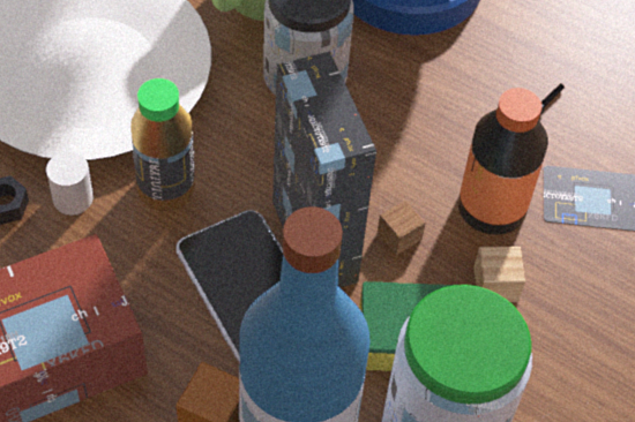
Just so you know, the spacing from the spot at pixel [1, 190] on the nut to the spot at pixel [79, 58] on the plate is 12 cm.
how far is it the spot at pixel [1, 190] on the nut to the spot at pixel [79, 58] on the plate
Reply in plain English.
It comes to 12 cm.
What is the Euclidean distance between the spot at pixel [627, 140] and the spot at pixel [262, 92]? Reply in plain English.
It comes to 24.4 cm.
